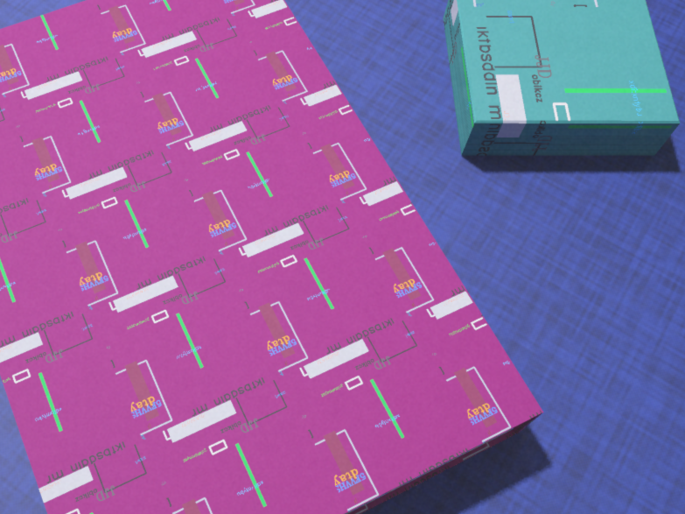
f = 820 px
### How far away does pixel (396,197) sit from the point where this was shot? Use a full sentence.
Seen from the camera, pixel (396,197) lies at a depth of 31.5 cm.

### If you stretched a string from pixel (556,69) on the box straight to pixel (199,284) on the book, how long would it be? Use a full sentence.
Pixel (556,69) on the box and pixel (199,284) on the book are 17.8 cm apart.

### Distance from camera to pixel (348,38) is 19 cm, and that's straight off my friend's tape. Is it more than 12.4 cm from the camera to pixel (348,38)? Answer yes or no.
yes

